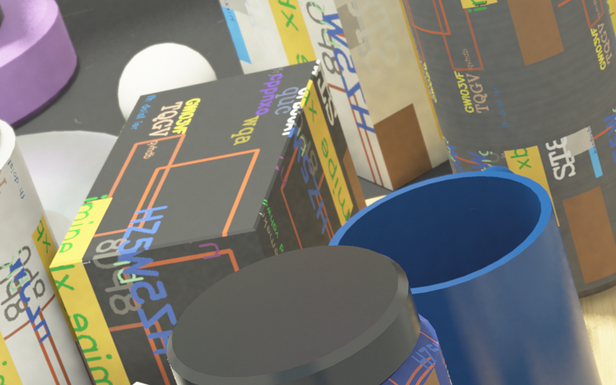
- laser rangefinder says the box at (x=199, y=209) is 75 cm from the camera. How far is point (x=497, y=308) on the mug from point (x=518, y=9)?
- A string stretched from point (x=497, y=308) on the mug to point (x=518, y=9) would measure 12 cm.
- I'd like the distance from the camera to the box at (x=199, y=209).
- In camera coordinates, the box at (x=199, y=209) has a depth of 75 cm.
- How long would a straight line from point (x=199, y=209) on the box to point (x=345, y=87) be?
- The distance from point (x=199, y=209) on the box to point (x=345, y=87) is 16 cm.
